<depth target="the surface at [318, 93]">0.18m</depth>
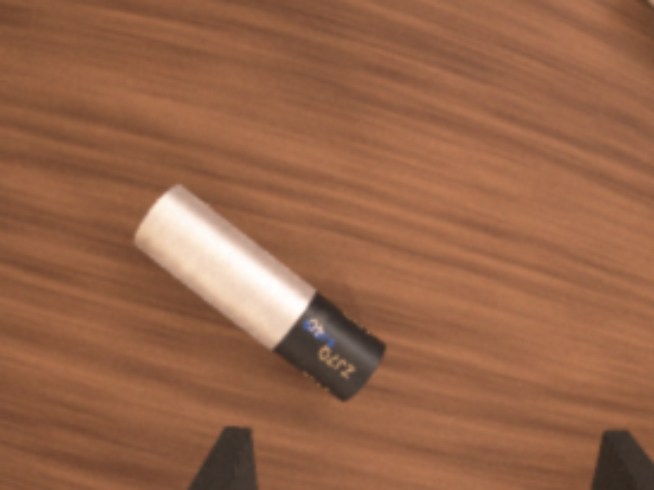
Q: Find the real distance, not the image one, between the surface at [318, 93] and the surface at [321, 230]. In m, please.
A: Approximately 0.042 m
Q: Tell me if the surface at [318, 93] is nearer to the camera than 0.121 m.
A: Nope
